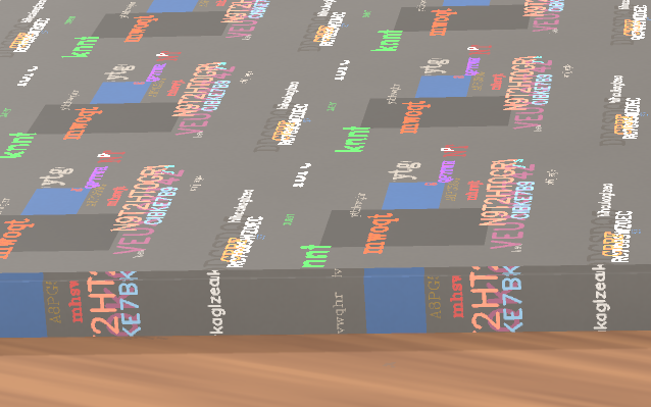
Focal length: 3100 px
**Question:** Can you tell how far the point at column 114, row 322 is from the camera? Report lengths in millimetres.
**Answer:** 445 mm

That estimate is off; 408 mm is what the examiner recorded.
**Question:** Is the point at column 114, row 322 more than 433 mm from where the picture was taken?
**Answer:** no

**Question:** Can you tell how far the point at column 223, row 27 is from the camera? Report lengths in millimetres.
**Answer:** 513 mm

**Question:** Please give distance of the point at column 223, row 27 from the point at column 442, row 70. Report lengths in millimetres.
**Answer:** 47 mm

